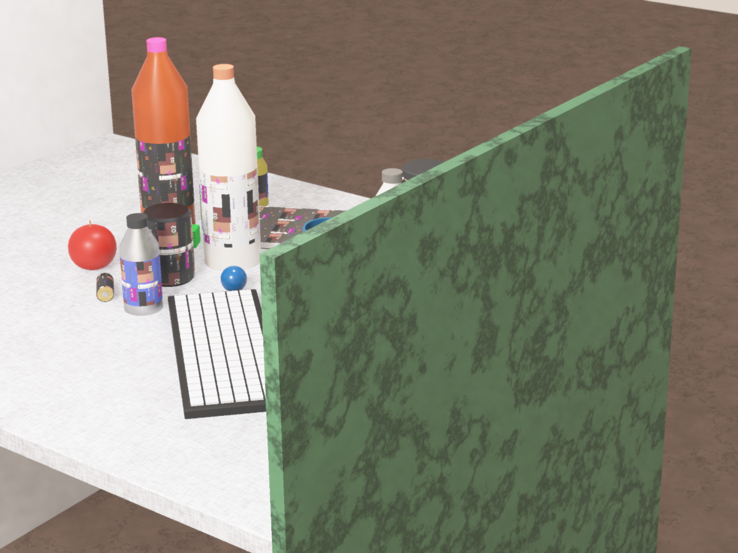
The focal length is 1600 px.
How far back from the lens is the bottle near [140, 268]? About 2.28 metres.
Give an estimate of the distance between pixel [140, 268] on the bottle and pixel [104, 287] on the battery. About 0.09 metres.
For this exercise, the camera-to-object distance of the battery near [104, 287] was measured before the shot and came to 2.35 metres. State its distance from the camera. 2.35 metres.
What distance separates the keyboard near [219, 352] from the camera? About 2.16 metres.
